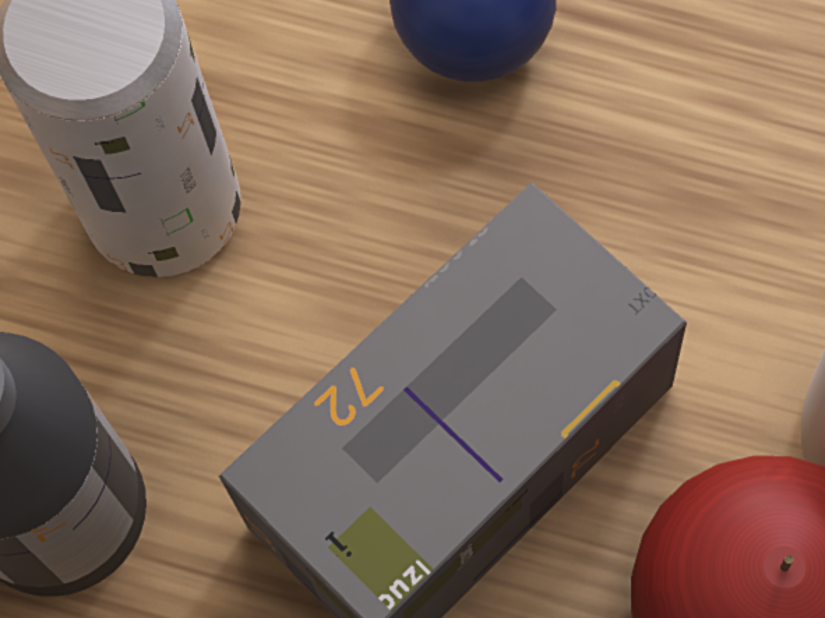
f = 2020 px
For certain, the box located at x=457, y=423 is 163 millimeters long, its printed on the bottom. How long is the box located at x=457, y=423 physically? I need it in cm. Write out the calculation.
Actual size: about 16.3 cm (from the question)
Answer: 16.3 cm
